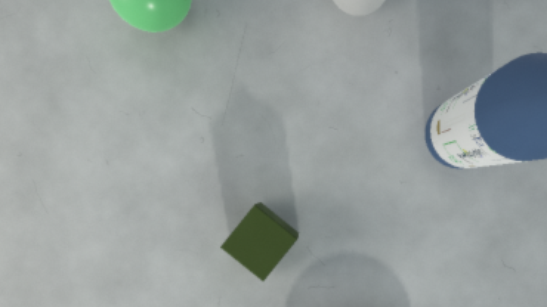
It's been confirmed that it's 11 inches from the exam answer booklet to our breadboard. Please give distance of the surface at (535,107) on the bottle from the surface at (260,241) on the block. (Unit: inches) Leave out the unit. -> 7.2
